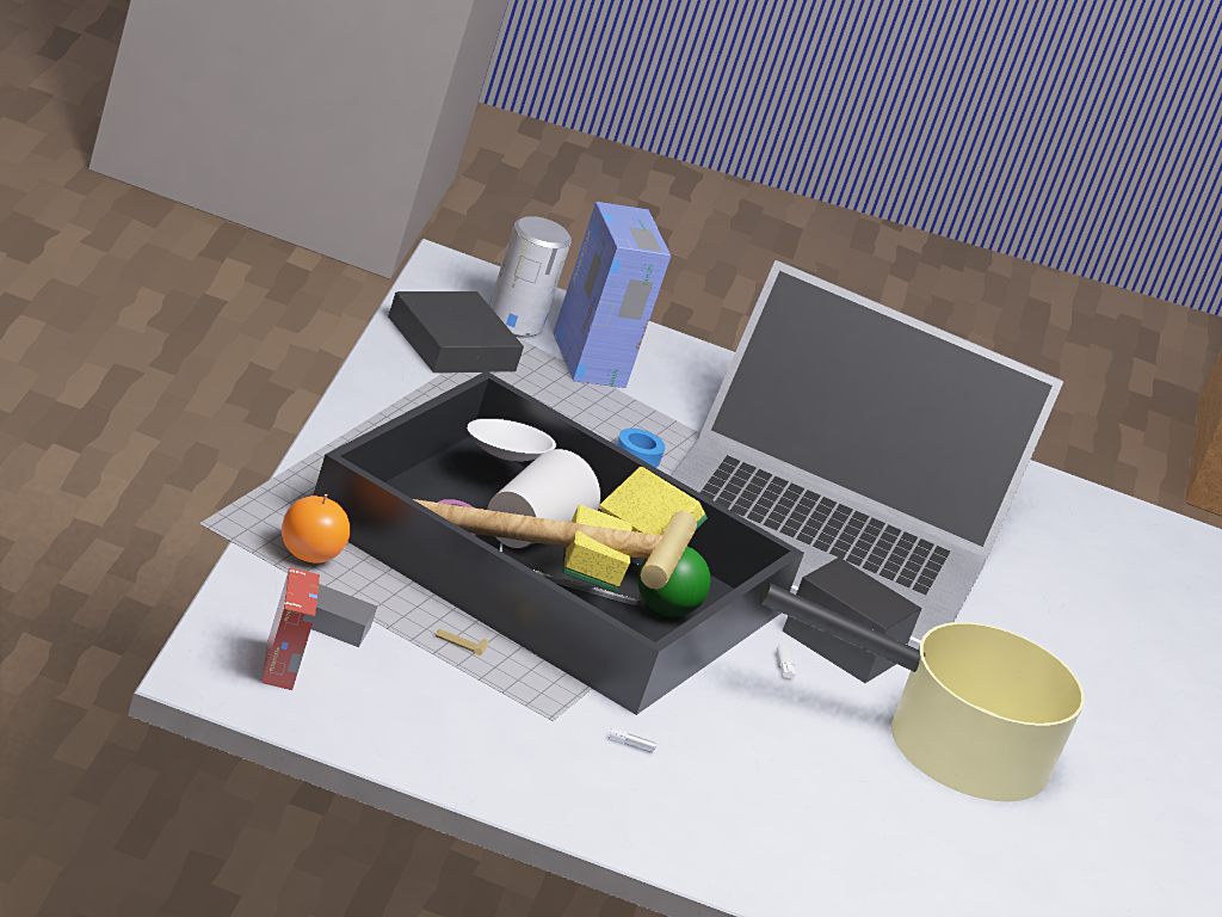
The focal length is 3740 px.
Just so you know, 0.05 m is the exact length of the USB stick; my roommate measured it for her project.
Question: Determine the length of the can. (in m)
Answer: Approximately 0.13 m.

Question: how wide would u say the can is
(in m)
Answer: Approximately 0.07 m.

